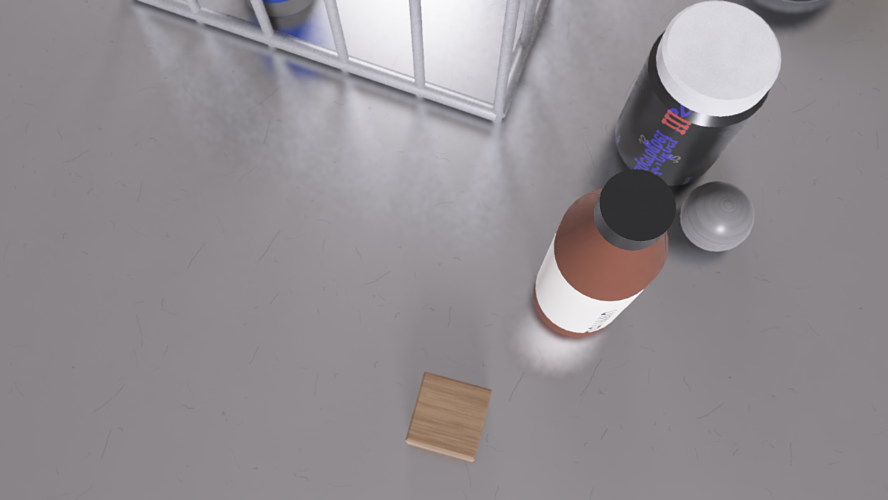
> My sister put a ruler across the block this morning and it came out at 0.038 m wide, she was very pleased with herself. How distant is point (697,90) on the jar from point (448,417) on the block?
0.213 m
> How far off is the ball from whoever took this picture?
0.455 m
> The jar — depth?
0.398 m
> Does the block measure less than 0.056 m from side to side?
yes
